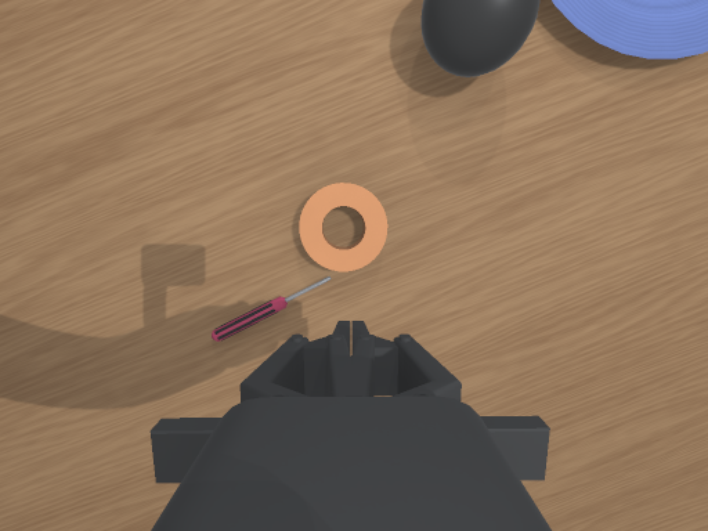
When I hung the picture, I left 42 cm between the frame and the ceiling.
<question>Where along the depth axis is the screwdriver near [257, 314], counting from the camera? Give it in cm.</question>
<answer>26 cm</answer>
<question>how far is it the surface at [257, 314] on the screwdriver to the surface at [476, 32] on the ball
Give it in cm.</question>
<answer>23.4 cm</answer>
